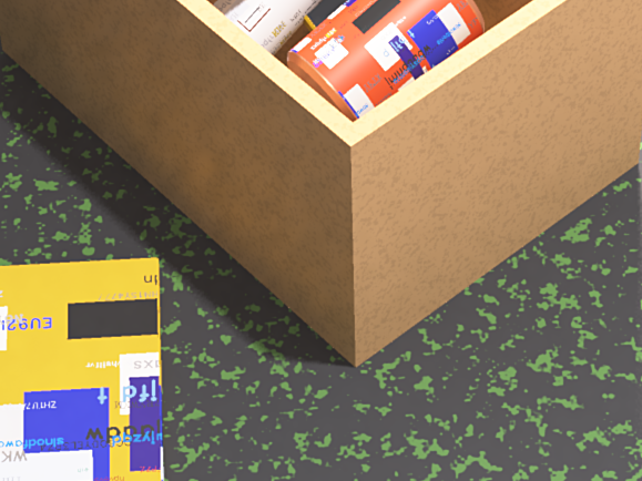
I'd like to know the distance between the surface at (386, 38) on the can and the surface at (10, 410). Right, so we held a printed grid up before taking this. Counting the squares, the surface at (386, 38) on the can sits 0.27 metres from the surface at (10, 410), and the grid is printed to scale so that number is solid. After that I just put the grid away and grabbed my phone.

0.27 metres

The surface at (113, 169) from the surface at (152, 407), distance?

0.17 metres

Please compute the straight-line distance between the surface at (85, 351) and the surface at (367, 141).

0.22 metres

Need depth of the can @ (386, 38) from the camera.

1.4 metres

